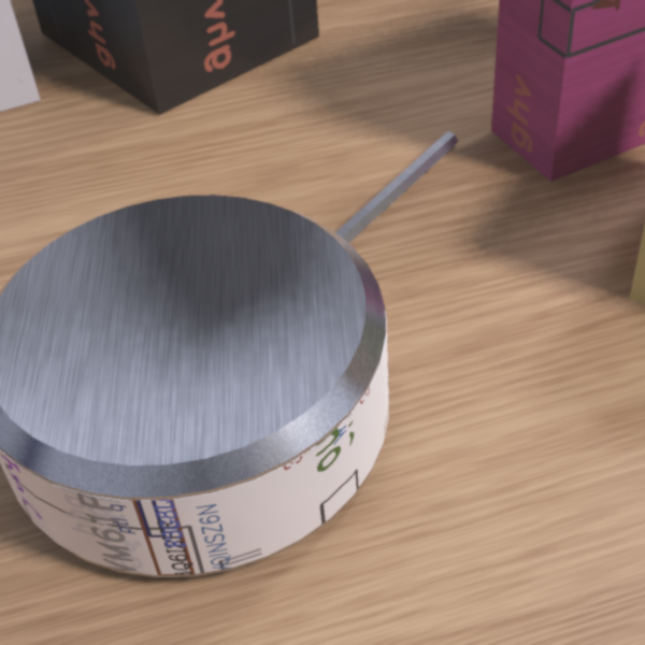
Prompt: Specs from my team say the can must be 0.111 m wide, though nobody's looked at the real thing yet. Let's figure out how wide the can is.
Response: Approximately 0.081 m.

